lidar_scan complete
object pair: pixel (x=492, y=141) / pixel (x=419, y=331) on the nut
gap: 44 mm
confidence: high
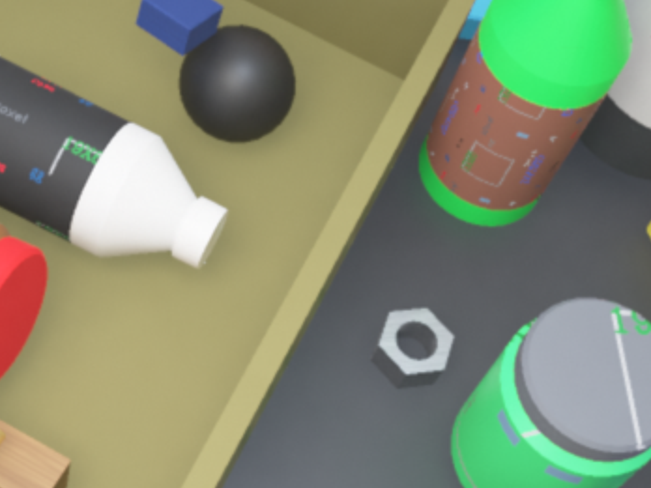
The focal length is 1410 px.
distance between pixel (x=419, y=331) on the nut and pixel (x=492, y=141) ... 44 mm
